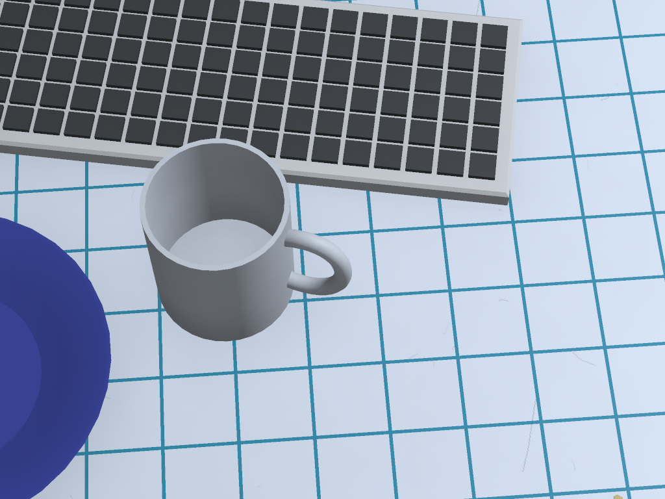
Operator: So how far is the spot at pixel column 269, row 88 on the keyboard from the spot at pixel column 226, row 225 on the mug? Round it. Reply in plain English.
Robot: My estimate is 9 cm.
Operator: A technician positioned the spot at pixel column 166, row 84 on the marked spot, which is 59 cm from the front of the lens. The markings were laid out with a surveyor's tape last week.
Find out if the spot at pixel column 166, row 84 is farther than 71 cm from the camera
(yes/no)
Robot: No.
